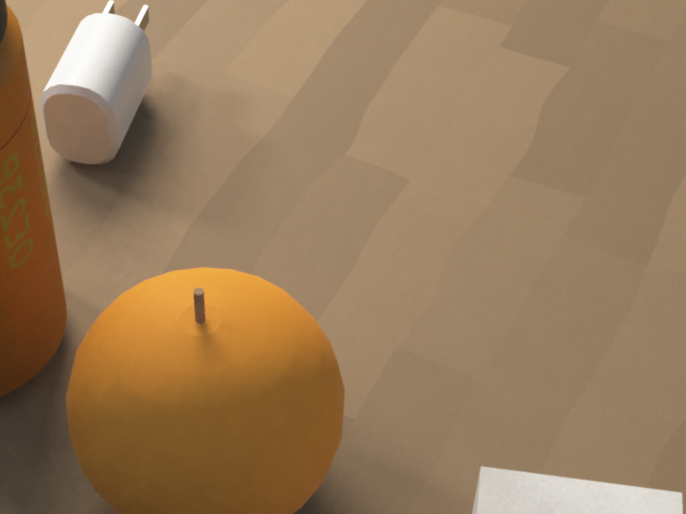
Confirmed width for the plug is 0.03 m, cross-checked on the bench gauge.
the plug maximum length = 0.05 m
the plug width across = 0.03 m
